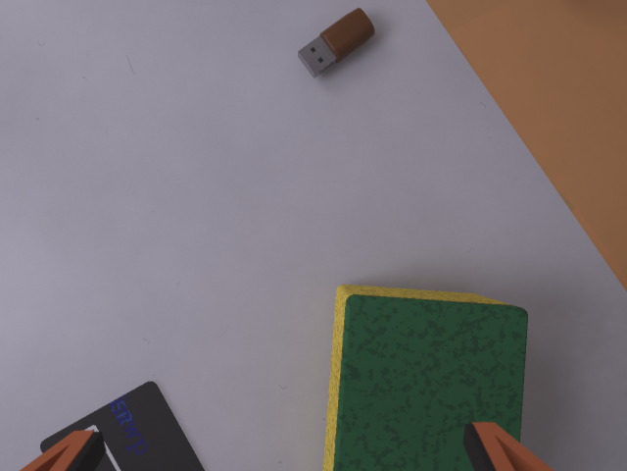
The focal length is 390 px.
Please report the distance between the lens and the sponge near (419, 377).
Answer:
The sponge near (419, 377) sits about 13.3 cm away.
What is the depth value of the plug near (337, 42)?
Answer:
That's 16.3 cm.
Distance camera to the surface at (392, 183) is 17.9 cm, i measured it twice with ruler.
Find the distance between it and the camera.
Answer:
It's 17.9 cm away.
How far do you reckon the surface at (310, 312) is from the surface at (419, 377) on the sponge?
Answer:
Straight line: 5.7 cm.
